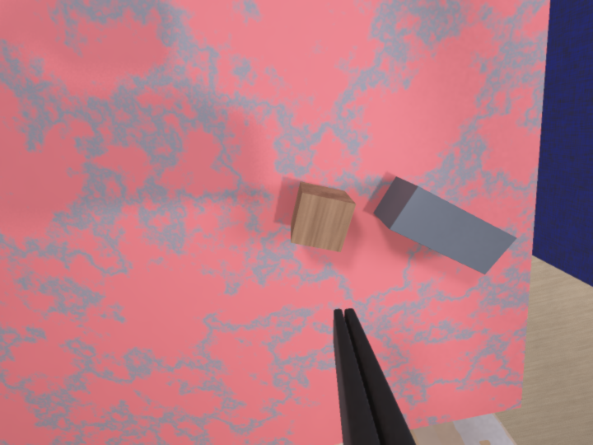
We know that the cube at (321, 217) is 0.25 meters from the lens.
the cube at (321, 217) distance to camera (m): 0.25
